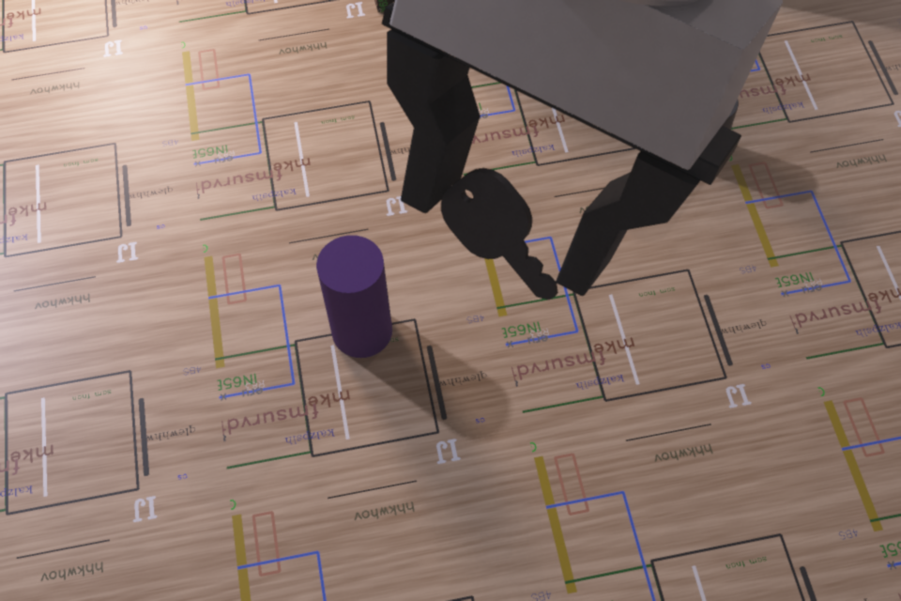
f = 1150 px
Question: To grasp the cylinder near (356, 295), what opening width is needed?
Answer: Approximately 3.5 centimetres

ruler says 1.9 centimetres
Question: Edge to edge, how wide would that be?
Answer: 1.9 centimetres

